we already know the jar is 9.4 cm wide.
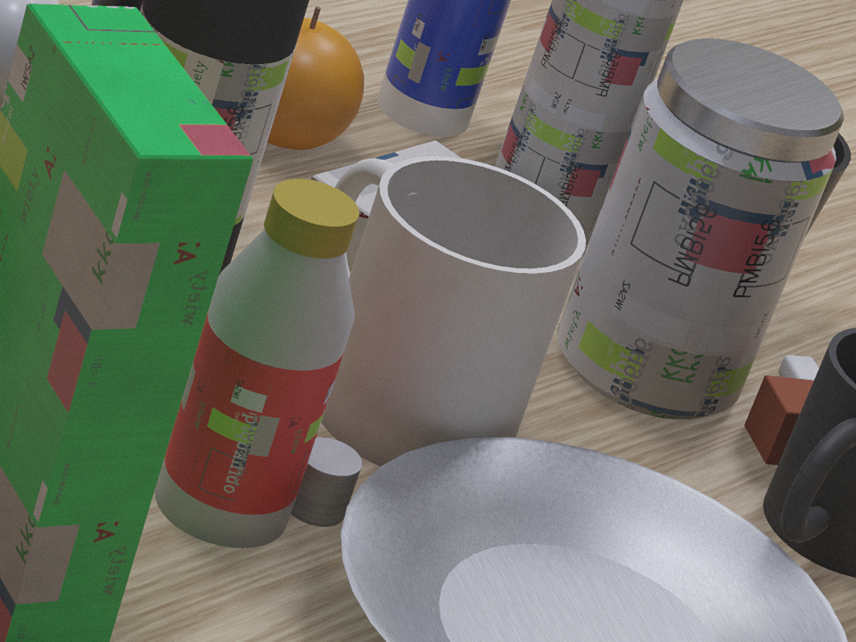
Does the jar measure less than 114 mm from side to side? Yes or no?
Yes.

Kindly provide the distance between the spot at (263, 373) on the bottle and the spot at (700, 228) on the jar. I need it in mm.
266

